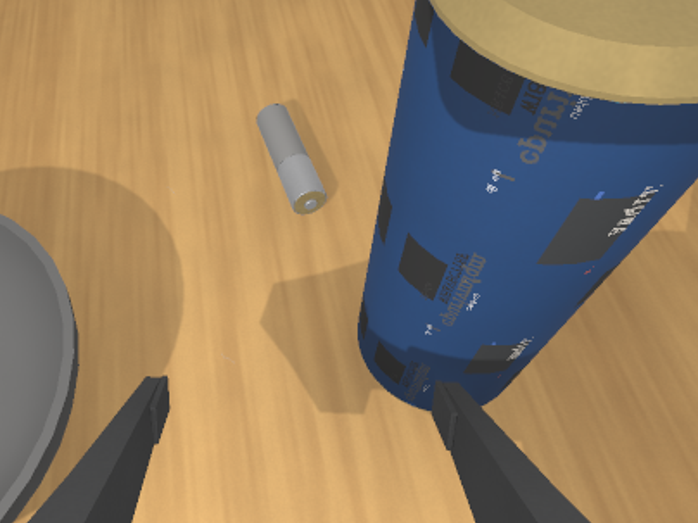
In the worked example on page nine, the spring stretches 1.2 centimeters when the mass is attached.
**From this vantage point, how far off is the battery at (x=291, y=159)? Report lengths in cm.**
Approximately 21.9 centimeters

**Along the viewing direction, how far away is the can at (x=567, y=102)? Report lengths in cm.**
Approximately 7.5 centimeters

